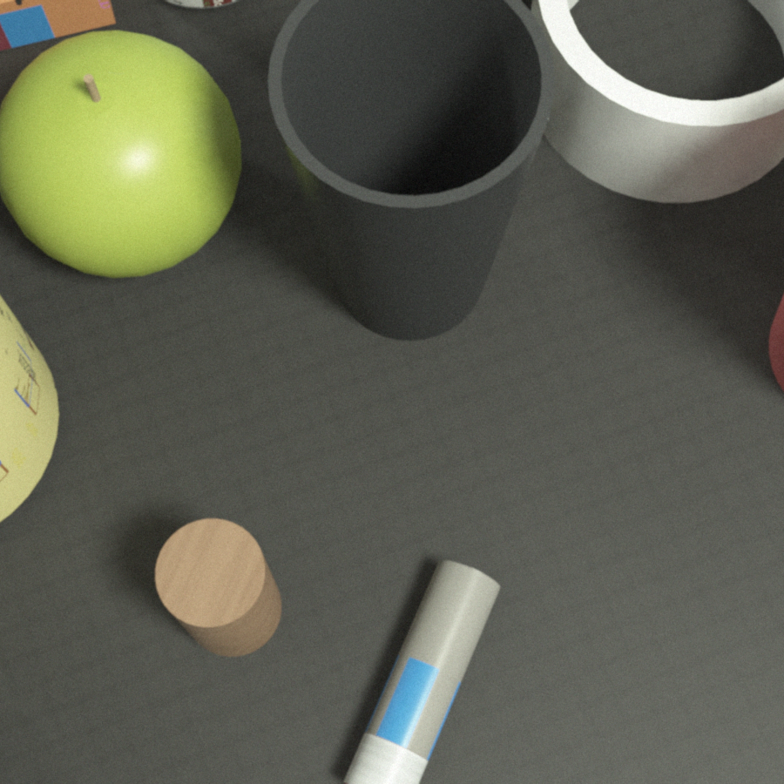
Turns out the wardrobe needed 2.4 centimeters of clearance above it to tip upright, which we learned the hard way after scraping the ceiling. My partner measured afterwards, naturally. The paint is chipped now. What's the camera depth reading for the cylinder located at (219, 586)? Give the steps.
Actual size ≈ 2.6 cm
Edge pixels: (180, 622), (261, 552)
Size in pixels = √((261 − 180)² + (622 − 552)²) = 107 px
Focal length ≈ 1440 px
Depth = focal length × actual size ÷ size in pixels = 1440 × 2.6 ÷ 107 = 35.0 cm
